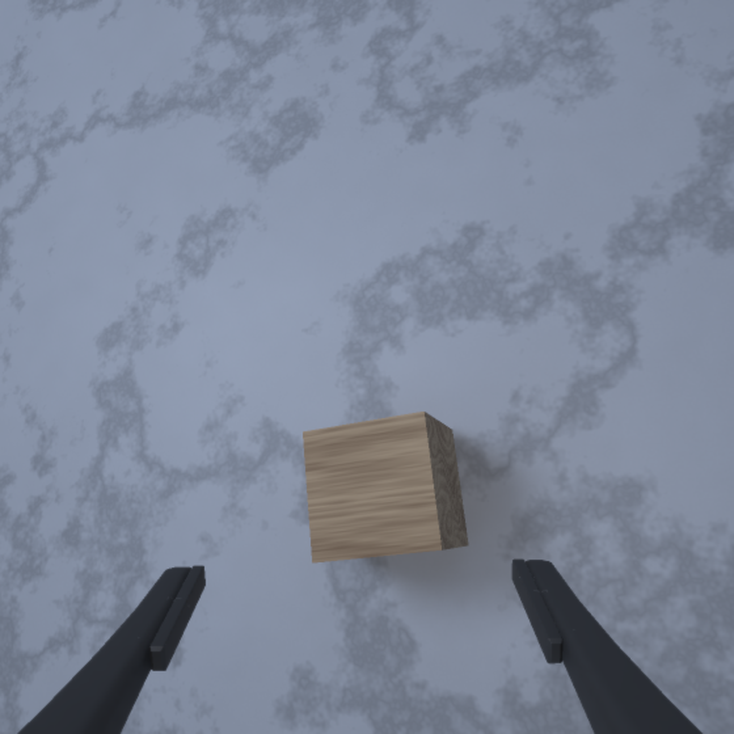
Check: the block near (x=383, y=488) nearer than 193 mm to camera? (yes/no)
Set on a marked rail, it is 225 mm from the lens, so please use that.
No.

